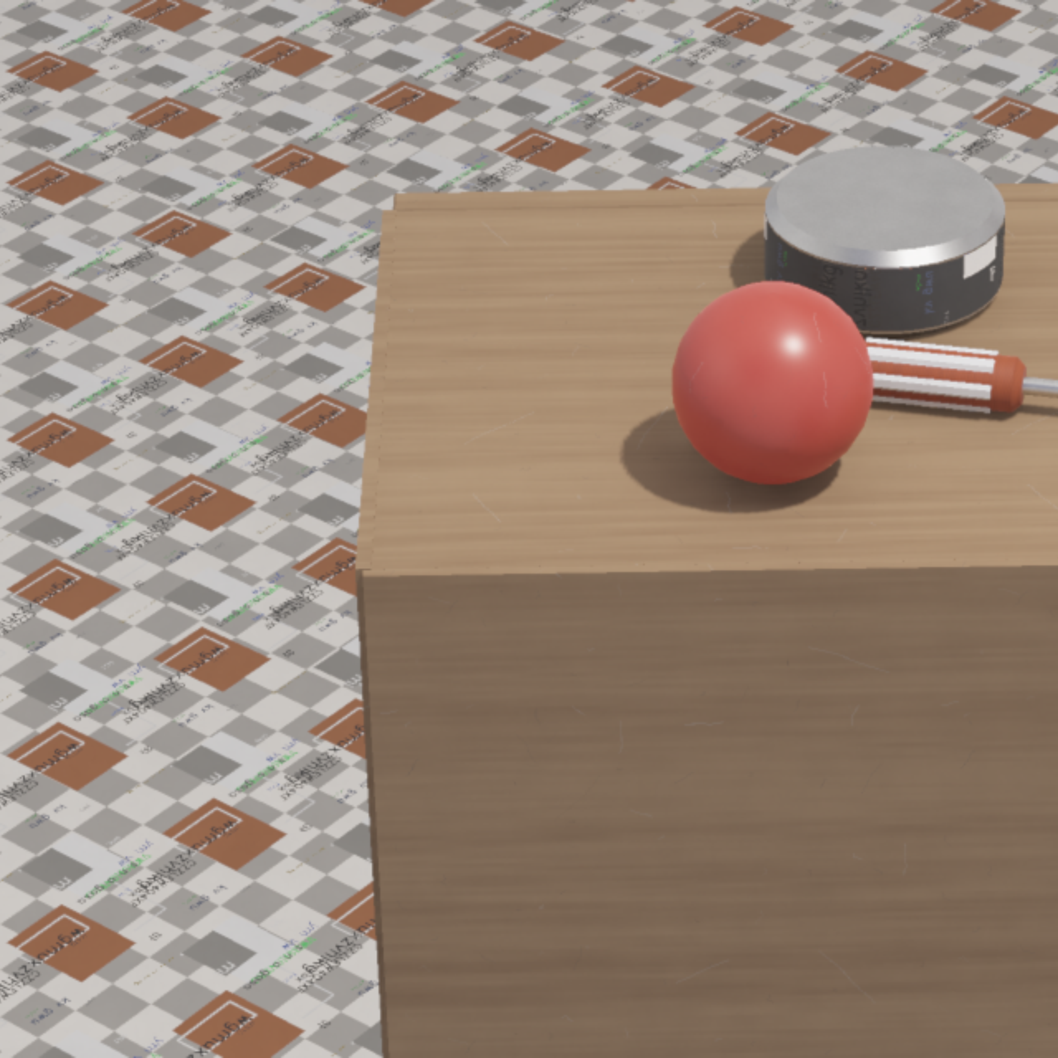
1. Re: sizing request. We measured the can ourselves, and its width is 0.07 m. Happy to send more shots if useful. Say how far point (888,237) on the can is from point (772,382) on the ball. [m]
0.11 m.
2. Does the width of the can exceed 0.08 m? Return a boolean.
False
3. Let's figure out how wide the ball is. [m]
0.05 m.
